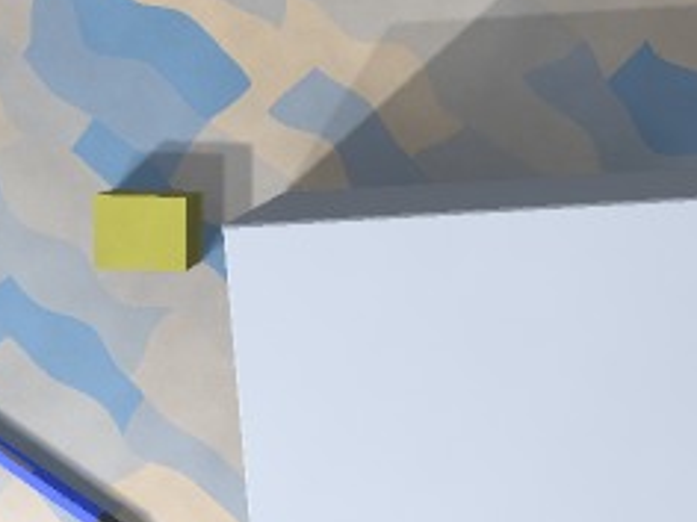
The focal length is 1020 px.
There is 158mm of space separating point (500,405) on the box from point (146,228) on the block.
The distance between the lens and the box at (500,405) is 313mm.
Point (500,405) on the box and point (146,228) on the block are 158mm apart.
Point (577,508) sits 316mm from the camera.
